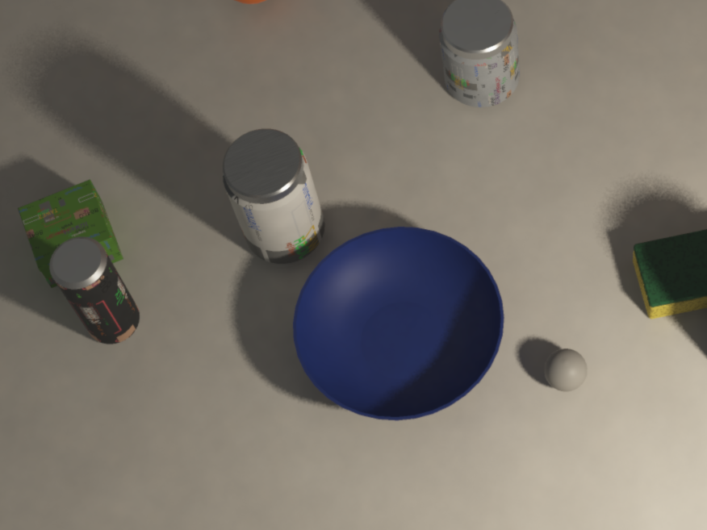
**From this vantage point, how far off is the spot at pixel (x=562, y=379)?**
Roughly 1.48 m.

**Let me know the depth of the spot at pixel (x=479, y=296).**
Roughly 1.53 m.

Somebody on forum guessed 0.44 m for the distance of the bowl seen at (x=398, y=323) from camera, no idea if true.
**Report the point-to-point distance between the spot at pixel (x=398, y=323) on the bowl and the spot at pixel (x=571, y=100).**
Roughly 0.3 m.

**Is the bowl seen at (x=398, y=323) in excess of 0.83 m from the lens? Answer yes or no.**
Yes.

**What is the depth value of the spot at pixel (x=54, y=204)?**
Roughly 1.61 m.

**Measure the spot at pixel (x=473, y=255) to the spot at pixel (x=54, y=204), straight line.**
Roughly 0.42 m.

